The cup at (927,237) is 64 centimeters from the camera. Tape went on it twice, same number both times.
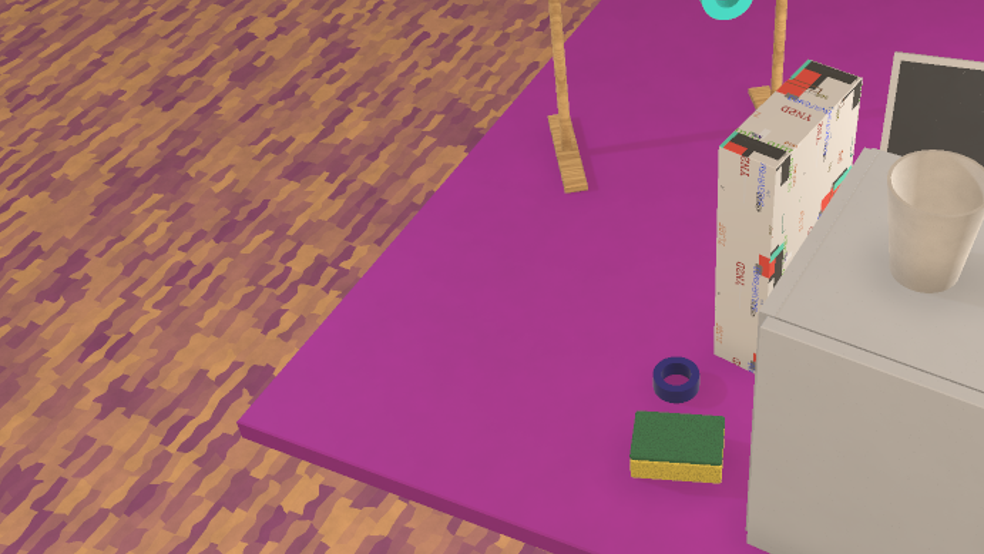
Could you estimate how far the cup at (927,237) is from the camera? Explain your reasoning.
Depth ≈ 64.0 cm (as stated)
No estimate is needed, so the answer is 64.0 cm.
